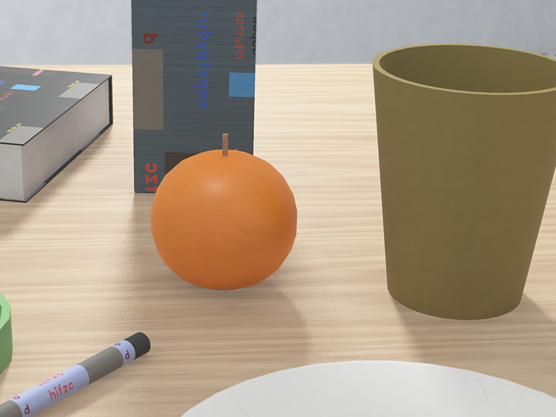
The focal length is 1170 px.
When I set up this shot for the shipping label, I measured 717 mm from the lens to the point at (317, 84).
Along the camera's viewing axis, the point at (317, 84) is 717 mm out.
